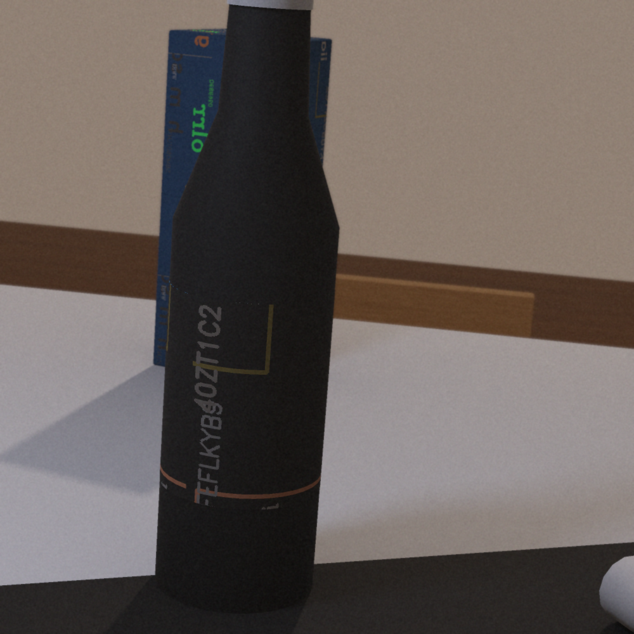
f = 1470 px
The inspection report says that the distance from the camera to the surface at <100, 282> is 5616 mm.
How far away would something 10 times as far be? 56160 mm
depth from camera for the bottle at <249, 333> 643 mm
